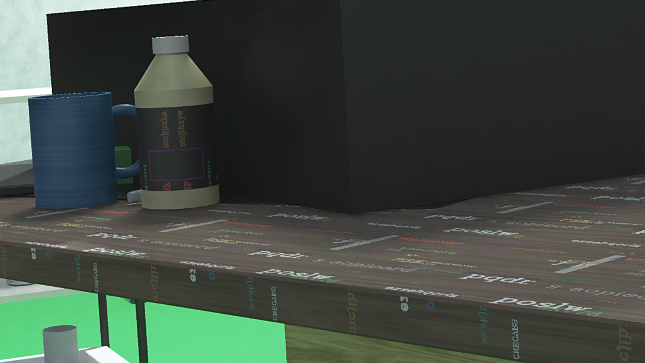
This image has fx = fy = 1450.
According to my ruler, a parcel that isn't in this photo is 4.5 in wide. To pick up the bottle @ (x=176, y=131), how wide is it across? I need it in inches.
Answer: 2.5 in.
